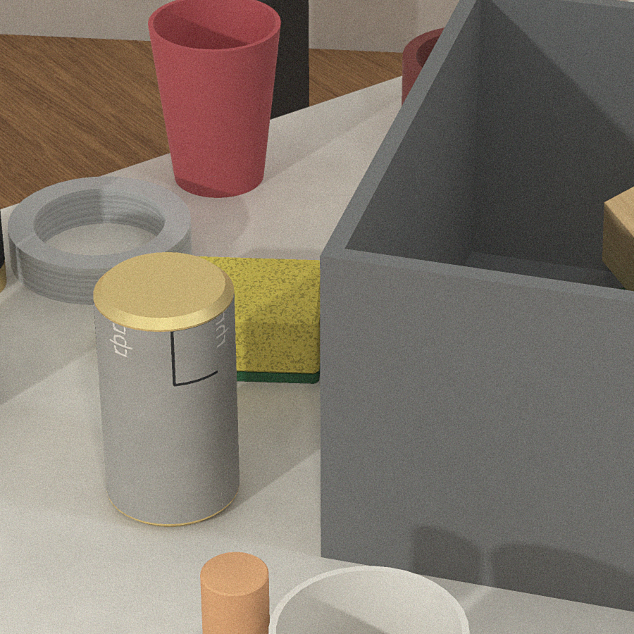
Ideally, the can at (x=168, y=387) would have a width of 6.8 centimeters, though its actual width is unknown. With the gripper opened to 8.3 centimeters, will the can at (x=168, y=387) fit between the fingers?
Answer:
yes
